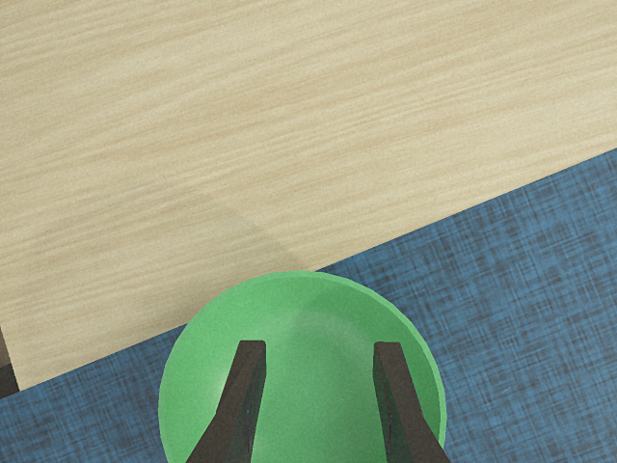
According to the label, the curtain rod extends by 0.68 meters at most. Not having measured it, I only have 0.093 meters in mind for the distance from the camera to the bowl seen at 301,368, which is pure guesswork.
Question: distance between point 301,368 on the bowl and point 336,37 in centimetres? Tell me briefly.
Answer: Around 20 centimetres, point to point.

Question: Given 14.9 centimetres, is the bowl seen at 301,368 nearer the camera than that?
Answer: no

